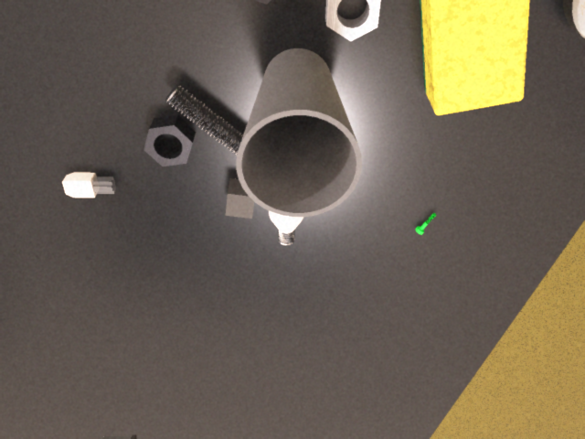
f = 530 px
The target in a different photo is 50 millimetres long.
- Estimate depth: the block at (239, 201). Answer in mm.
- 416 millimetres
